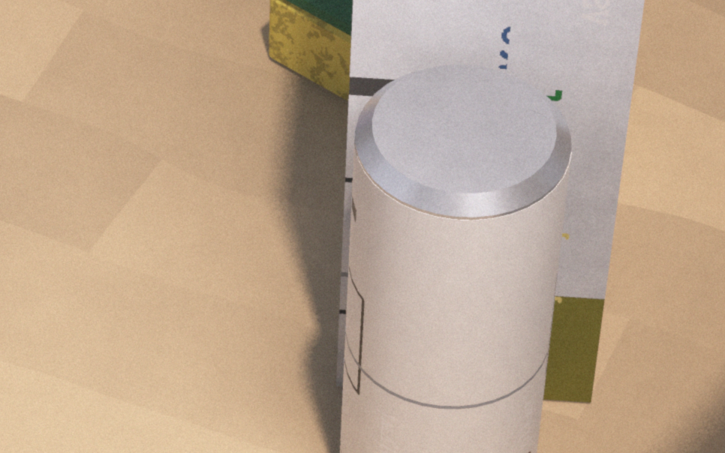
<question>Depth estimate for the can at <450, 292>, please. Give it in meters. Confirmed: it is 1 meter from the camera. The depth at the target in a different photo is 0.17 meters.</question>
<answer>That's given as 1 meter.</answer>
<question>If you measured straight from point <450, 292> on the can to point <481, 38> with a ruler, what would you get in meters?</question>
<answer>I get 0.08 meters.</answer>
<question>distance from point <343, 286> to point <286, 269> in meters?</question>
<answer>I get 0.08 meters.</answer>
